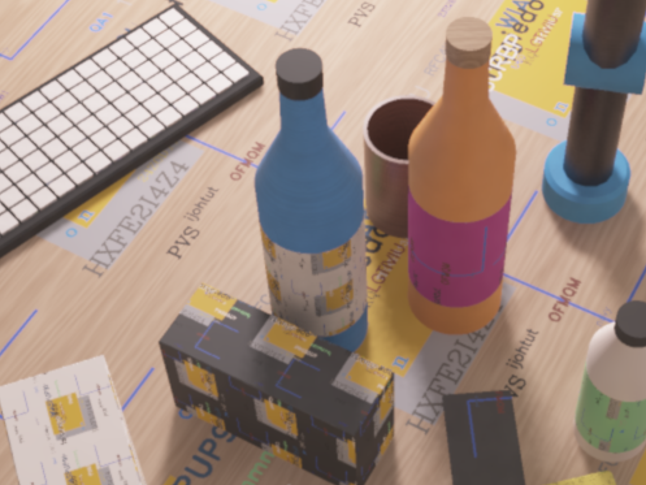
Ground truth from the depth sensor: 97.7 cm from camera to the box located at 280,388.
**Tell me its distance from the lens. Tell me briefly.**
The depth of the box located at 280,388 is 97.7 cm.

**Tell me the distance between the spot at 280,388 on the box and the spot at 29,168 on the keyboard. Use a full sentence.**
The direct distance between the spot at 280,388 on the box and the spot at 29,168 on the keyboard works out to 36.2 cm.

